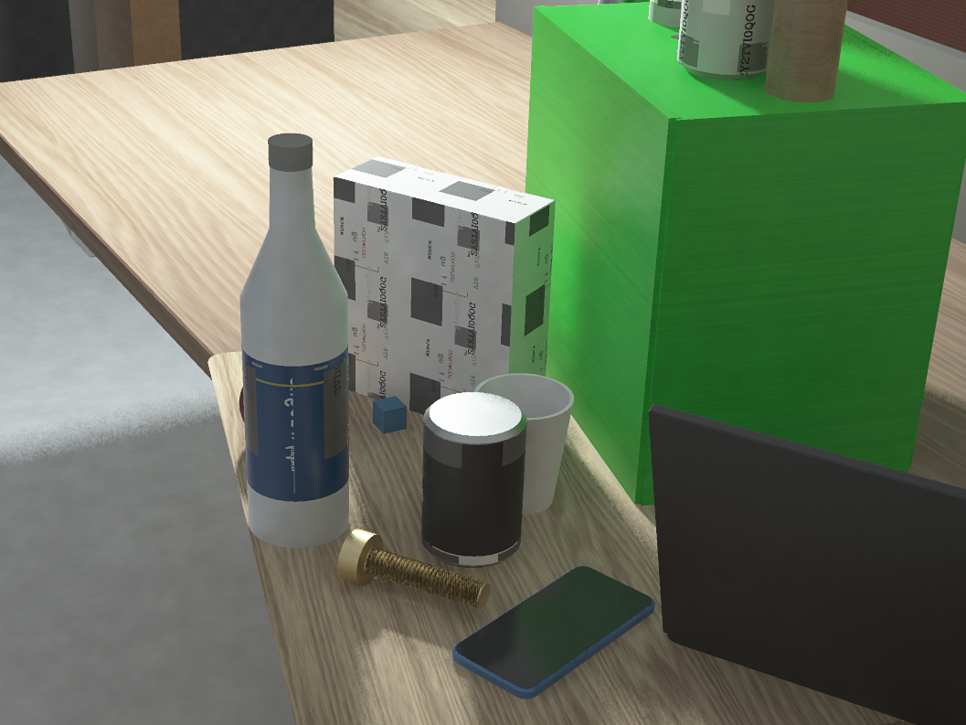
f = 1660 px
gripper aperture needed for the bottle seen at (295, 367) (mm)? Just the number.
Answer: 74
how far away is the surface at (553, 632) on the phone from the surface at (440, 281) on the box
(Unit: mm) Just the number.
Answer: 346
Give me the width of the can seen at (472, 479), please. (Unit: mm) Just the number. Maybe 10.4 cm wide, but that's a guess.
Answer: 72
